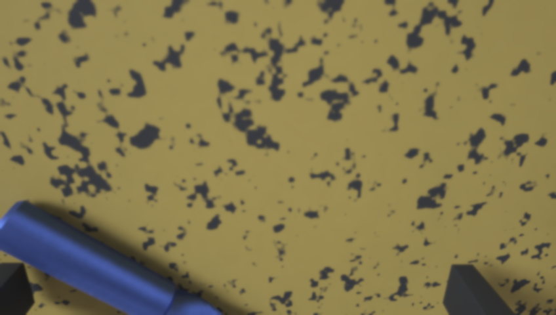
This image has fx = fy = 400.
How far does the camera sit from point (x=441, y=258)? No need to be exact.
Close to 11 centimeters.
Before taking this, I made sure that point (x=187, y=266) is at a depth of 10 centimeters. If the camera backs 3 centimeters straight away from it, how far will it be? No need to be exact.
That would be 13 centimeters.
